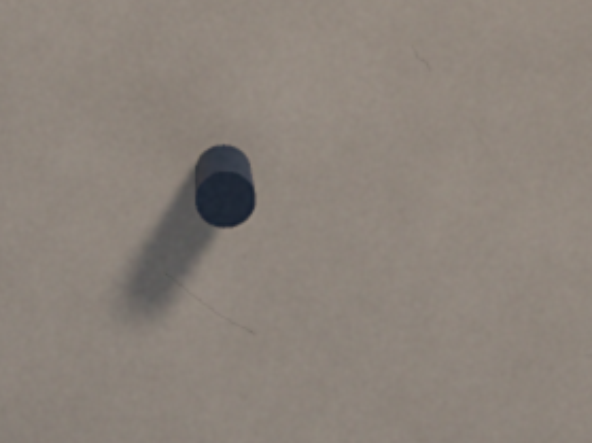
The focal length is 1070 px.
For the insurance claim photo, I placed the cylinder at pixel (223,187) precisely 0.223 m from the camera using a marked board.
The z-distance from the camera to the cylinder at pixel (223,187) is 0.223 m.
